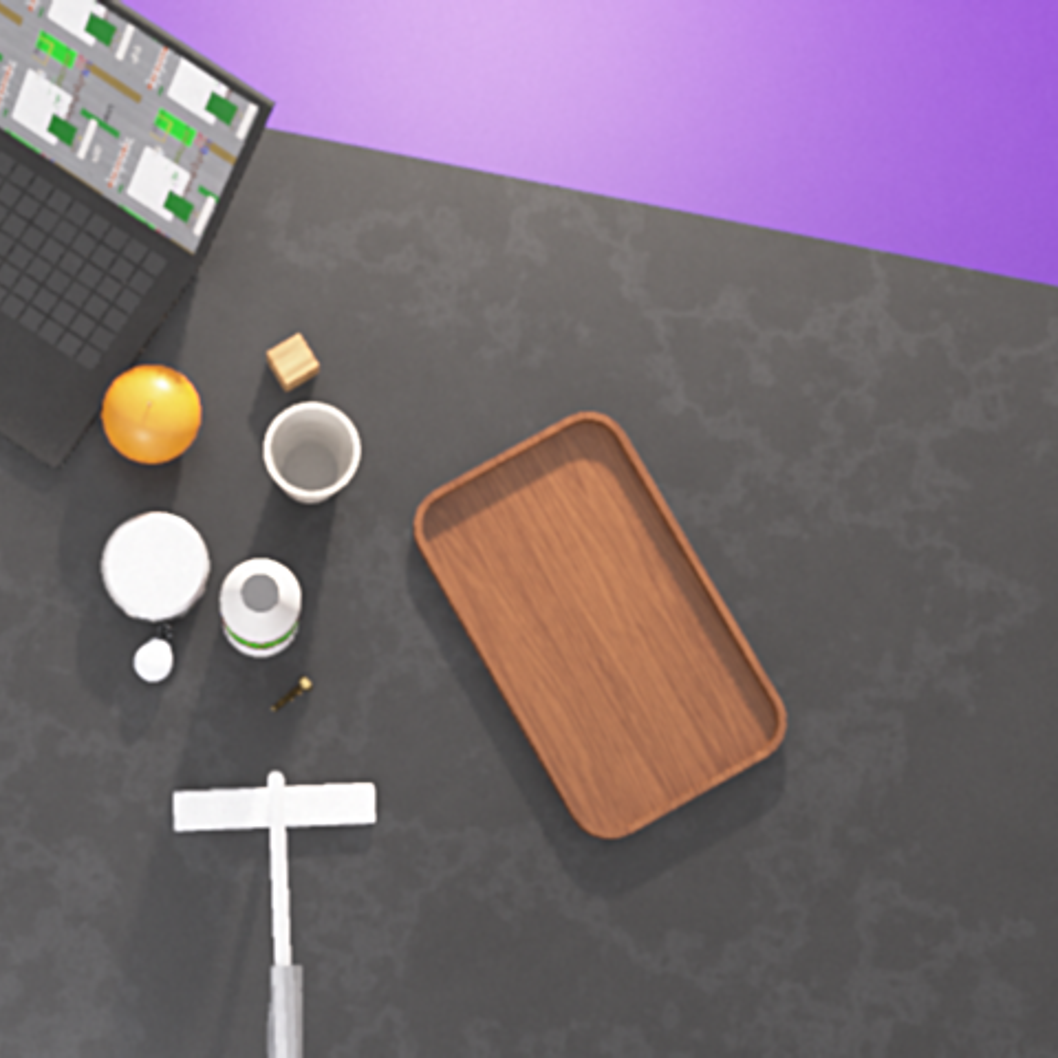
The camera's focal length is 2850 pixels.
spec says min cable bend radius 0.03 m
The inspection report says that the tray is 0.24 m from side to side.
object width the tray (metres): 0.24
